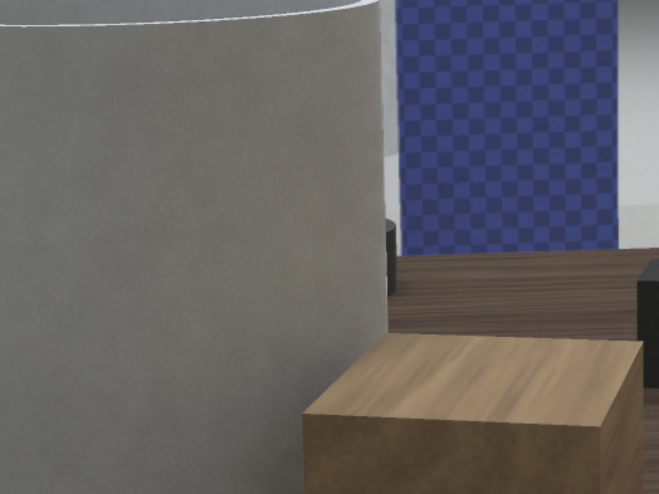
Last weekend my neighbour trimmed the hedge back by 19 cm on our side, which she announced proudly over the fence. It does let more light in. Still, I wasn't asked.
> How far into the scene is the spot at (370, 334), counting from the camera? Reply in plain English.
Close to 35 cm.
